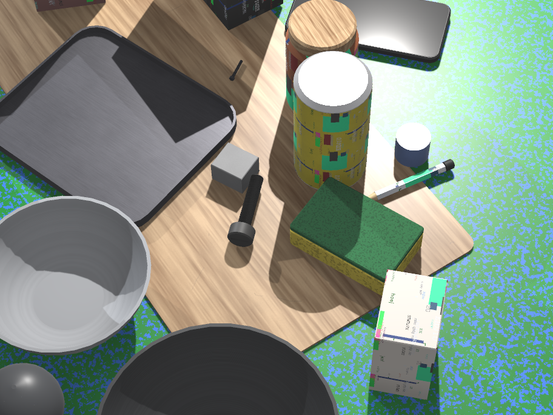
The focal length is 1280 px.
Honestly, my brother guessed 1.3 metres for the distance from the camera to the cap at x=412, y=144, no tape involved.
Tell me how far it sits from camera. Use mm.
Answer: 1145 mm.
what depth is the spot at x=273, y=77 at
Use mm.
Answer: 1223 mm.
